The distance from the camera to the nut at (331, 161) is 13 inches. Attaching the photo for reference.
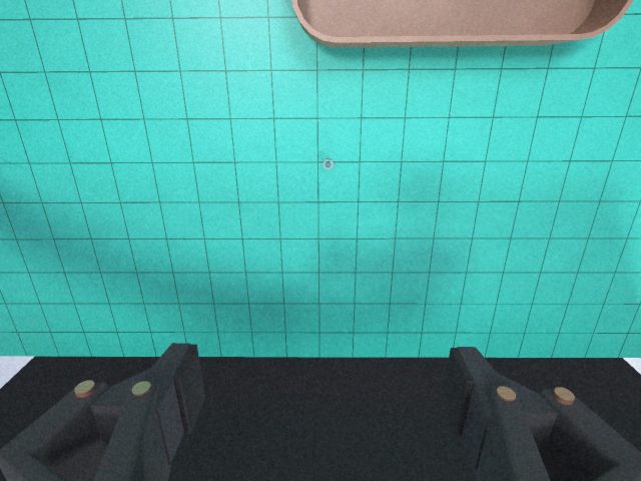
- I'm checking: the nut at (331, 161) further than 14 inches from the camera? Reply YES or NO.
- NO
